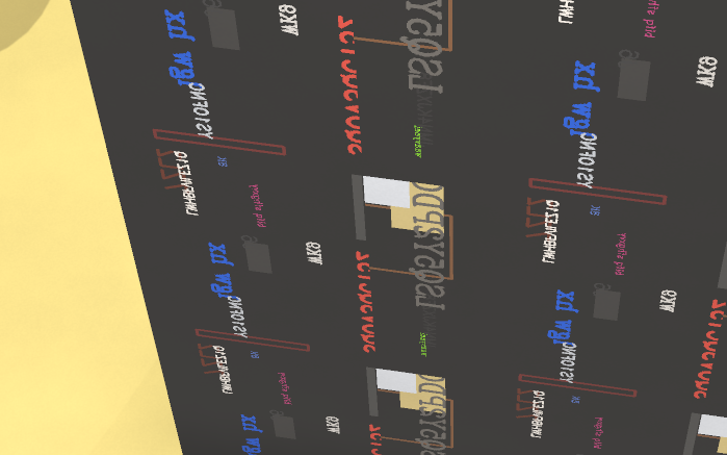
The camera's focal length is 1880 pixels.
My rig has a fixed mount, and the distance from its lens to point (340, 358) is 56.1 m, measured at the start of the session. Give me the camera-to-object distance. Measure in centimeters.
I think there's been a mix-up: it looks like 56.1 centimetres, not 56.1 m.
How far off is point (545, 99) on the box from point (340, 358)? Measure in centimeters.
14.6 centimetres
